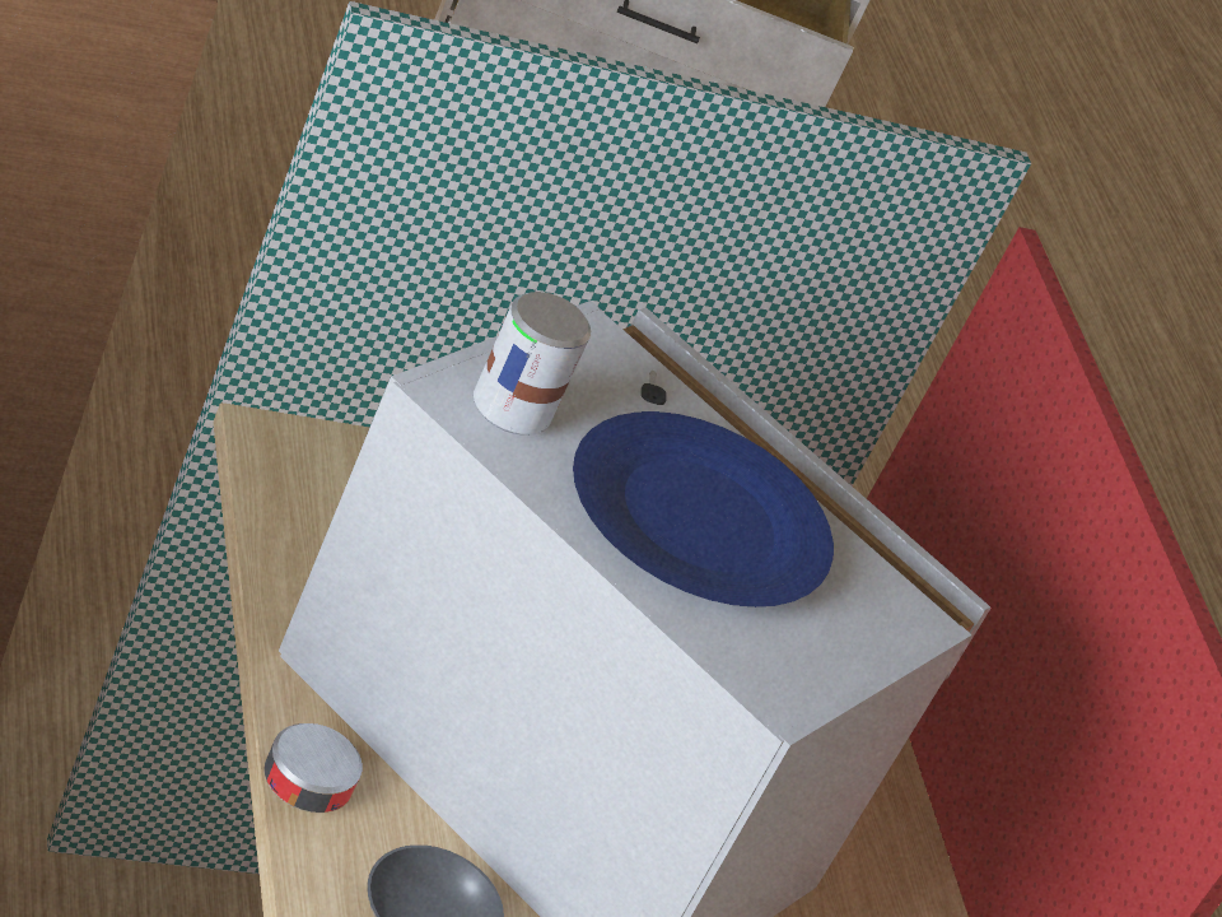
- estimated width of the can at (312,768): 8 centimeters
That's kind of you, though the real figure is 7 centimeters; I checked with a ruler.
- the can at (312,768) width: 7 centimeters
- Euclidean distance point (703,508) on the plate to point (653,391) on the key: 13 centimeters
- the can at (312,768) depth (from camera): 216 centimeters
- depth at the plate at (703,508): 213 centimeters
